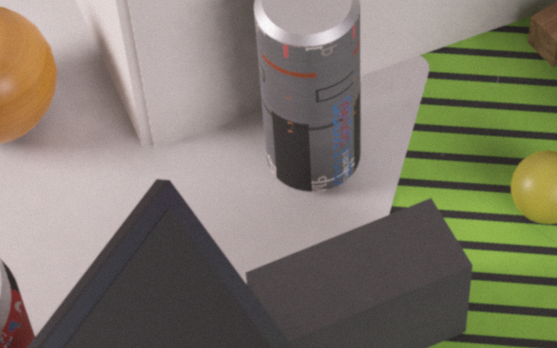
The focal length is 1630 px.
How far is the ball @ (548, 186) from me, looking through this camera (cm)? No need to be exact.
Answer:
86 centimetres
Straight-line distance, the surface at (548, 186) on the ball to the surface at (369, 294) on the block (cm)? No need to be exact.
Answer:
13 centimetres
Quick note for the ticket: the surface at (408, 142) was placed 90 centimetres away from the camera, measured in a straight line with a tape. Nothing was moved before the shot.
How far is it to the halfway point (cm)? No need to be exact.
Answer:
45 centimetres
